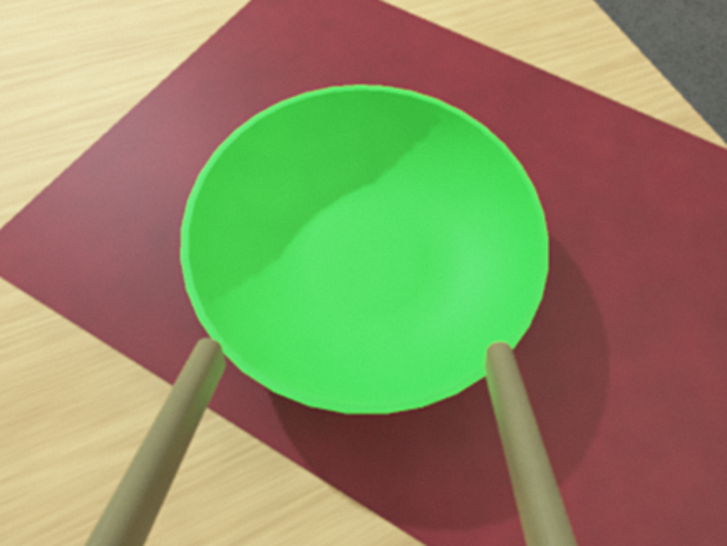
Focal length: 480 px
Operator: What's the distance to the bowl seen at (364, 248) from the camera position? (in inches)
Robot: 10.3
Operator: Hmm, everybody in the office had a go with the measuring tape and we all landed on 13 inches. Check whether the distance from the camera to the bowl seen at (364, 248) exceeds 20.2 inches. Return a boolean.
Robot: False
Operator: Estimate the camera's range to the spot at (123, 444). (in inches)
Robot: 11.3
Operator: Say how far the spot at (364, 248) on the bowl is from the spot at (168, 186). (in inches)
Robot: 6
